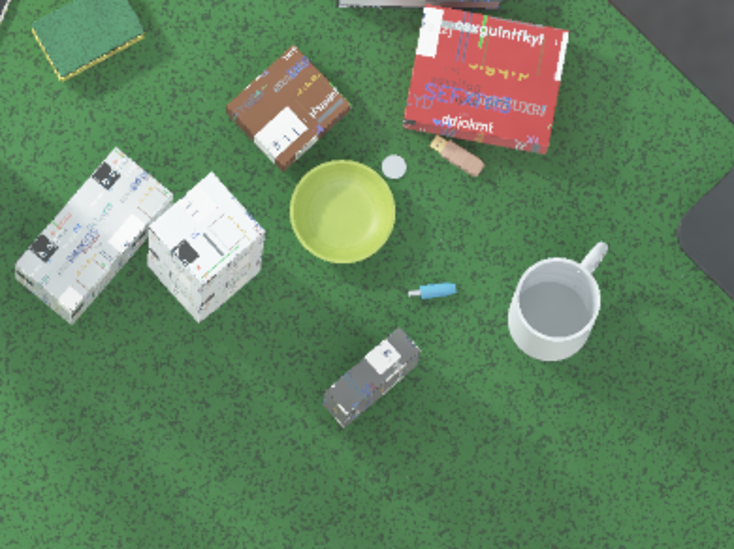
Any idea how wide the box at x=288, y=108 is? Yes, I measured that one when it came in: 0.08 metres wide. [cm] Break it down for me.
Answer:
Real span = 8.0 cm, as given
So the width is 8.0 cm.
